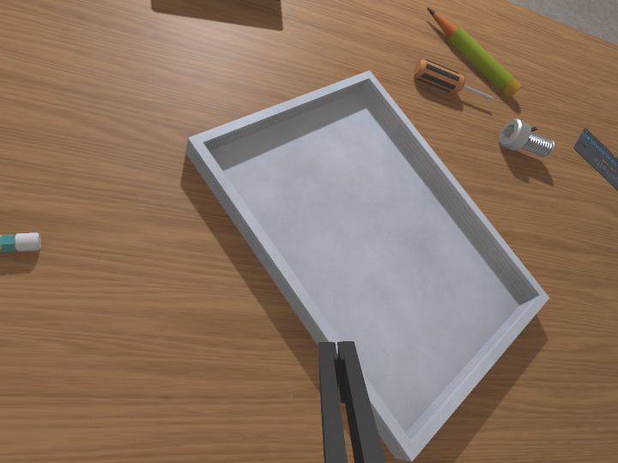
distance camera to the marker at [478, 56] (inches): 18.7
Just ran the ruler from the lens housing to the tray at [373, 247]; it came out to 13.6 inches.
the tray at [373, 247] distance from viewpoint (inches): 13.6
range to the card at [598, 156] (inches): 20.8
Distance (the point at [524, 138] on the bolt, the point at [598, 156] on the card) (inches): 6.5
